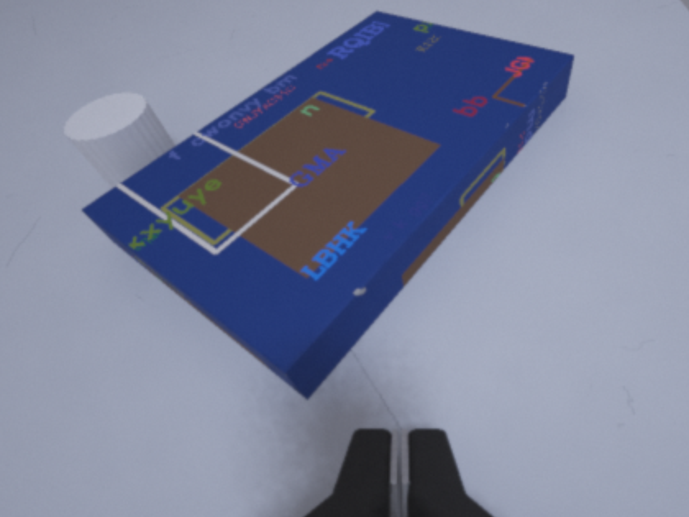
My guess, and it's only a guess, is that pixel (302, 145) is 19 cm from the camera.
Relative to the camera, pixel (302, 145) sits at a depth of 17.1 cm.
